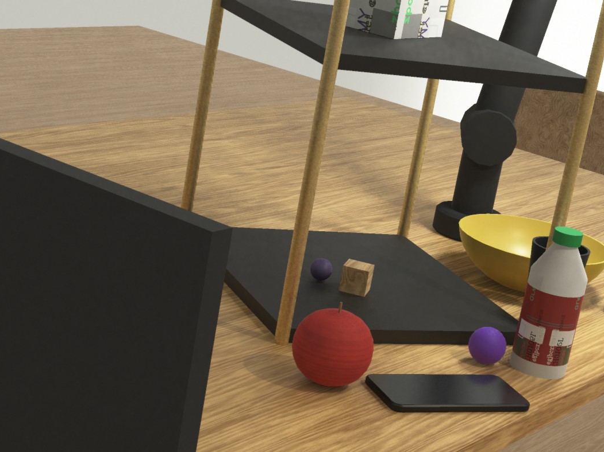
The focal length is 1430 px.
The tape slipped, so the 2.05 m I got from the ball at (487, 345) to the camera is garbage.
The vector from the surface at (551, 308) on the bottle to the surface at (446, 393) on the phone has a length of 0.17 m.
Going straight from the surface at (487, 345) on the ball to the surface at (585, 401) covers 0.13 m.
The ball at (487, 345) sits 1.49 m from the camera.
